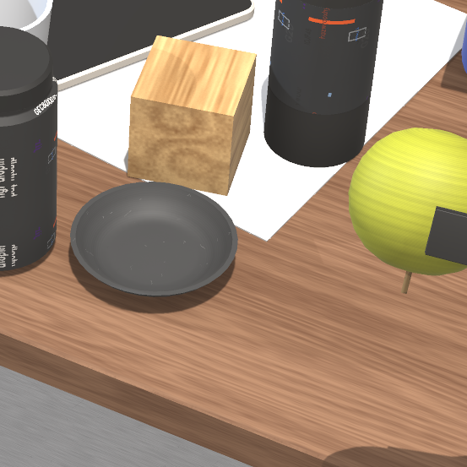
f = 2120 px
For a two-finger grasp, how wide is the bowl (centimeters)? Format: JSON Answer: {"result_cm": 9.2}
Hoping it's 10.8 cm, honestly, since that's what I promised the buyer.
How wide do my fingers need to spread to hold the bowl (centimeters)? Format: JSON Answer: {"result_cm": 9.2}
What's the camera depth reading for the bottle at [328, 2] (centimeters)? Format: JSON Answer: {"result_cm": 115.7}
